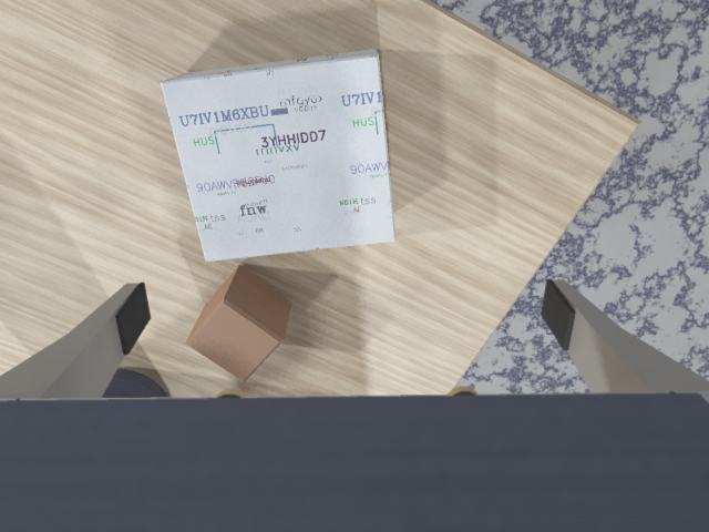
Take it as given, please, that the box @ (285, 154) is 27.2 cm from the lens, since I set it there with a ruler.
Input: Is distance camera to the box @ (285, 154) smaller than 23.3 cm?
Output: no
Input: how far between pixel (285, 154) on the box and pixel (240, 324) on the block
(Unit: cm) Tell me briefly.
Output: It comes to 9.8 cm.
